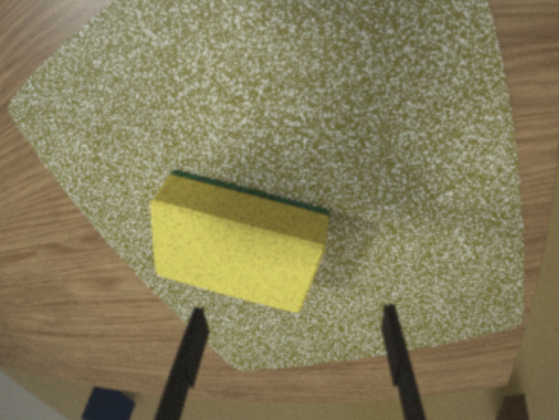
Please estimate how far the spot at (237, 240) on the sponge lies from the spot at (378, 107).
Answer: 11.5 cm or so.
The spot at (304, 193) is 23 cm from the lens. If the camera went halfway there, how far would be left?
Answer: It works out to 11.5 cm.
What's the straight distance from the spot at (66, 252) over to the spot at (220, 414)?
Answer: Straight line: 231.1 cm.
